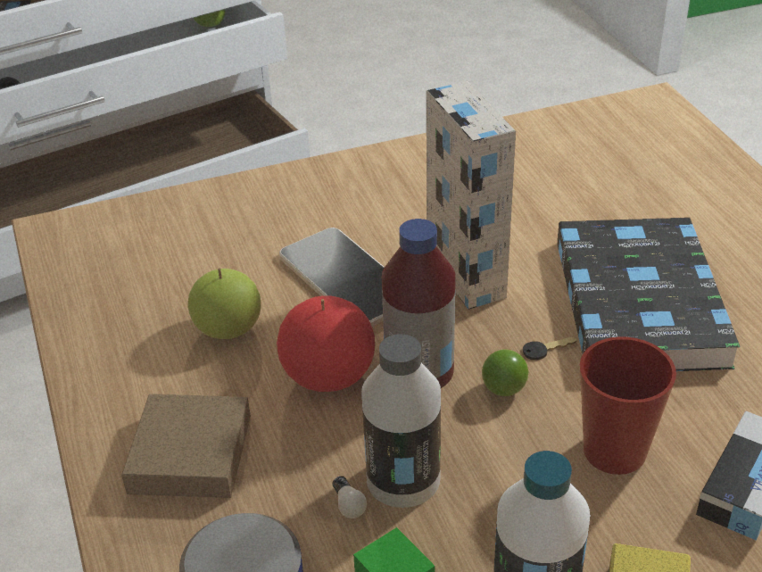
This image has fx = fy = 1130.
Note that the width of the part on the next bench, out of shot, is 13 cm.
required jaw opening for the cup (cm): 6.2
